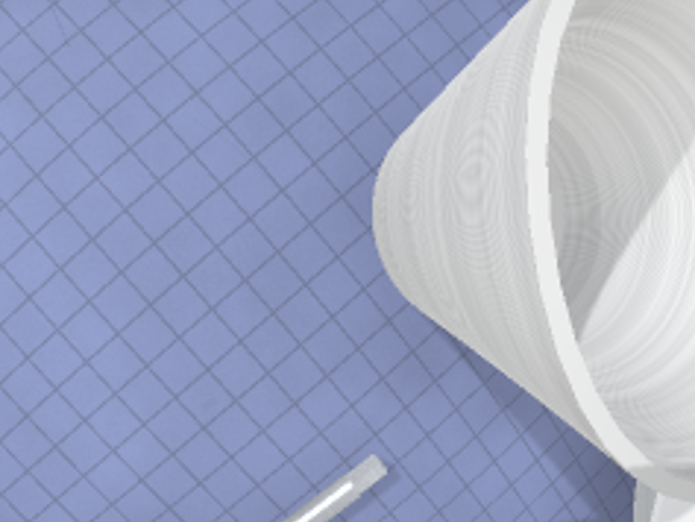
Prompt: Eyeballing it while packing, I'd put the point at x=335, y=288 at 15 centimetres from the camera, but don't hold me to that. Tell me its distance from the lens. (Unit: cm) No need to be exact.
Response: 17 centimetres

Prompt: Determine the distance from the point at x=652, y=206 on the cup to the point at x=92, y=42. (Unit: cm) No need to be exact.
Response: 15 centimetres

